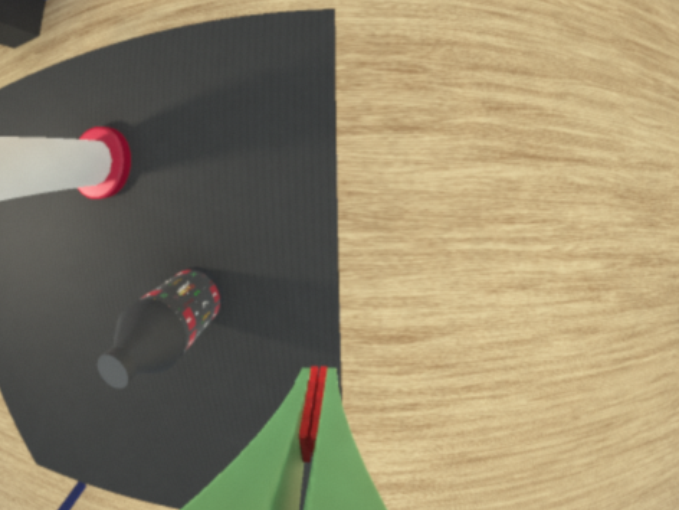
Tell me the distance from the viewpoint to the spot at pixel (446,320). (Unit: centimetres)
Close to 125.9 centimetres.
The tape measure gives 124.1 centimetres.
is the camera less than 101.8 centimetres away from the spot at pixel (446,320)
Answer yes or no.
No
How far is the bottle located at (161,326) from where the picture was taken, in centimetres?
The depth is 26.9 centimetres.
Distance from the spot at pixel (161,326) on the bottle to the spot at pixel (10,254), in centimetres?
I get 40.4 centimetres.
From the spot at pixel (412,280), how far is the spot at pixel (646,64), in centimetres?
I get 143.2 centimetres.
